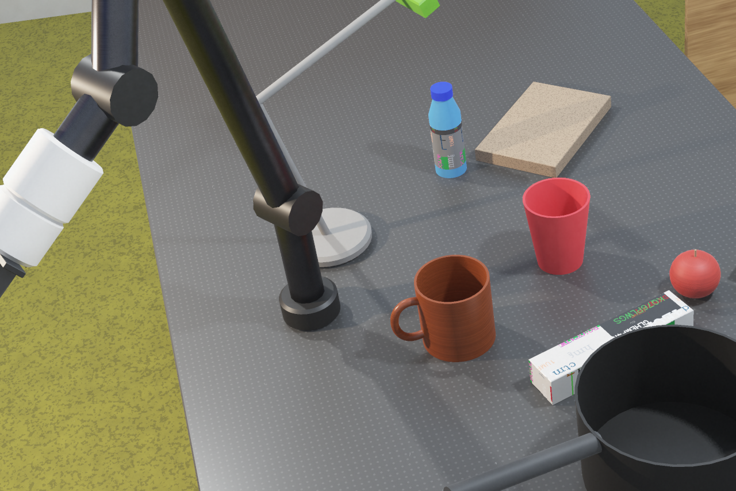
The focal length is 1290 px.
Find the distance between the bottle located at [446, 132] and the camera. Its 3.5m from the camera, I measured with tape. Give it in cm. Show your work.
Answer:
Depth = 350.0 cm (as stated)
No estimate is needed, so the answer is 350.0 cm.
